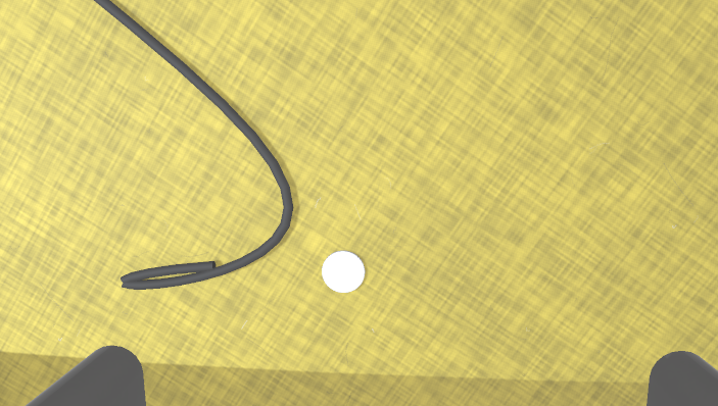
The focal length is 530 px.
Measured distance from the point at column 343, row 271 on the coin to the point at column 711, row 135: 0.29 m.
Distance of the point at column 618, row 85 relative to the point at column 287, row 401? 0.354 m
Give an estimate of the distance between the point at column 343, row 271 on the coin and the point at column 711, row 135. 0.29 m
